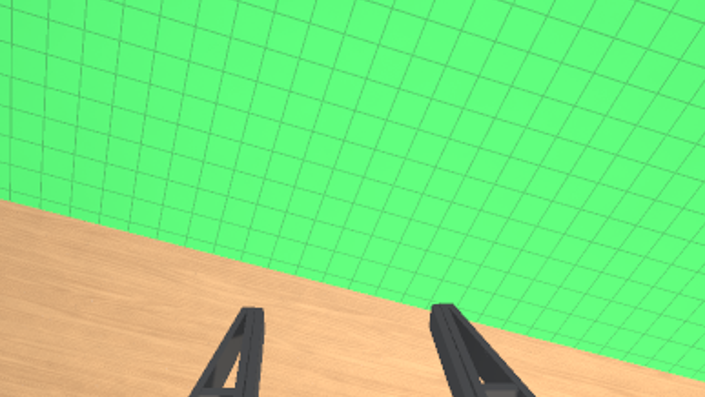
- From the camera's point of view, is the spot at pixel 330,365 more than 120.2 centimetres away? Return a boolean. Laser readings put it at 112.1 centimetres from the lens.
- false
